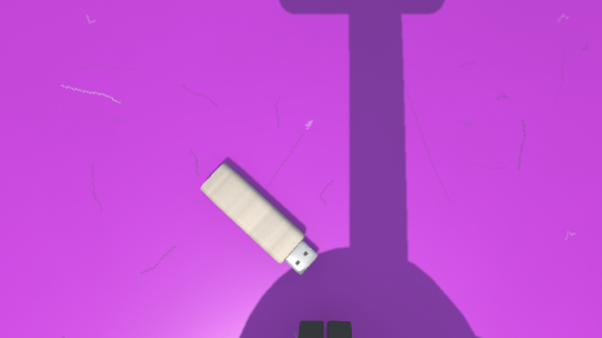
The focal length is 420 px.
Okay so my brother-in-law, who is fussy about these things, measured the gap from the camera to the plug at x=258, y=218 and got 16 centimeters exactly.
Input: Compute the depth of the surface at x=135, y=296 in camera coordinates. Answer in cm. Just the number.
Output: 17
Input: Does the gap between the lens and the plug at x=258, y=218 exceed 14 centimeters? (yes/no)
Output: yes
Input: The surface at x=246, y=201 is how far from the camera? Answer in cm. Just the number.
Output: 16
